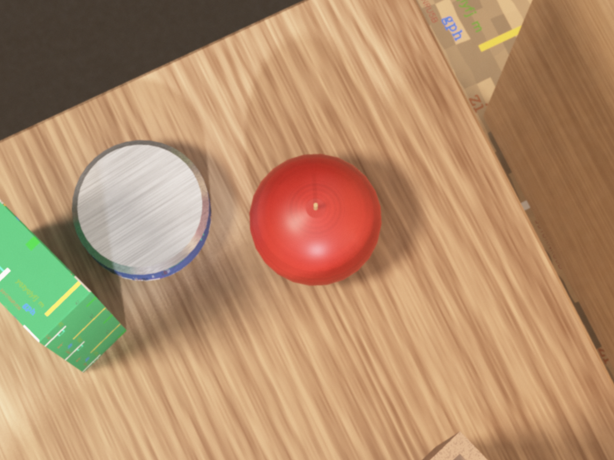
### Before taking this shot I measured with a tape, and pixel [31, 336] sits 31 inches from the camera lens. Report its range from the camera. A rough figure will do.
31 inches

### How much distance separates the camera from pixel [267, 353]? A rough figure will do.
31 inches

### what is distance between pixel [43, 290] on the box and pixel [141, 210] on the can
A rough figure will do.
5 inches

